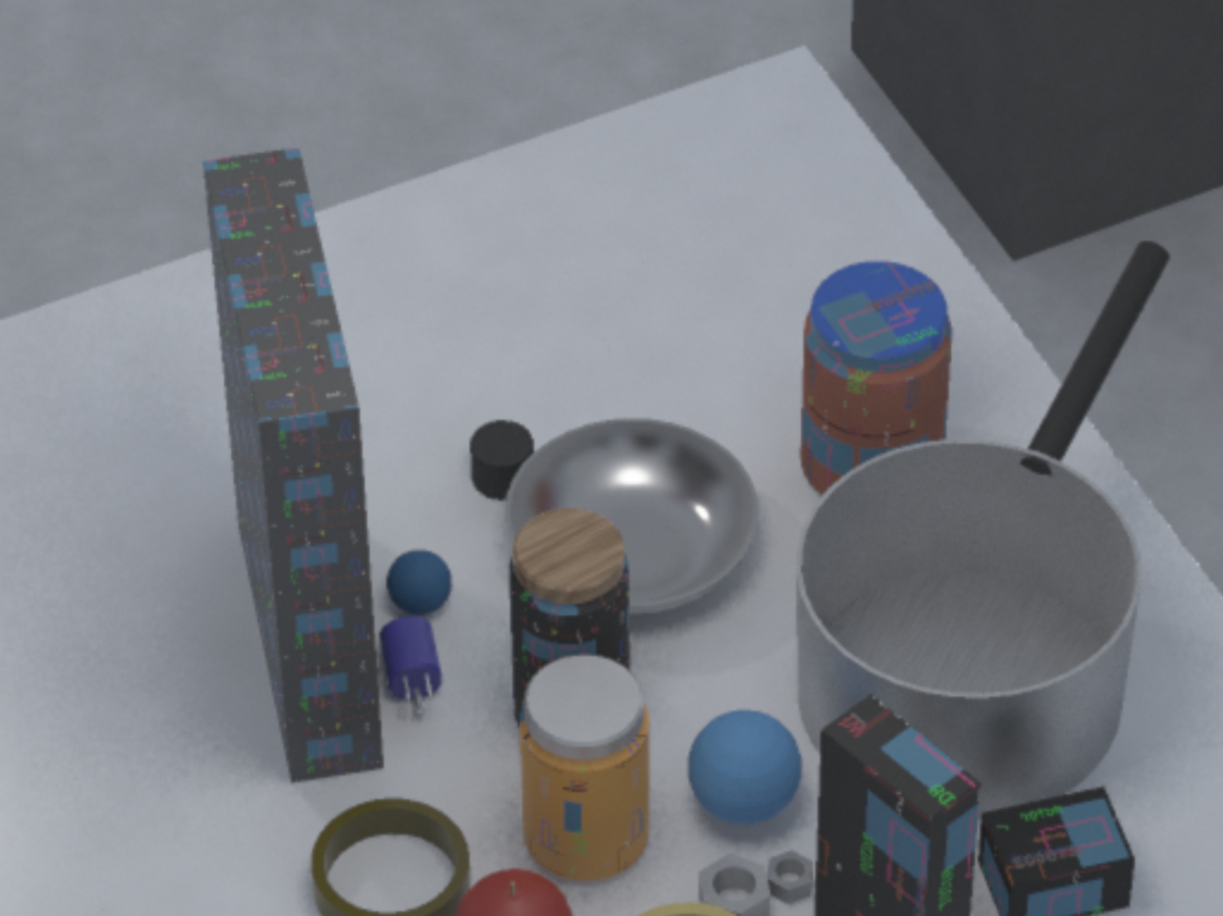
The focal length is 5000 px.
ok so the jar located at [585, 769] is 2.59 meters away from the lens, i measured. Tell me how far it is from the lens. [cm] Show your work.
Depth: about 259.0 cm, as given
There's nothing to calculate: the depth is 259.0 cm.
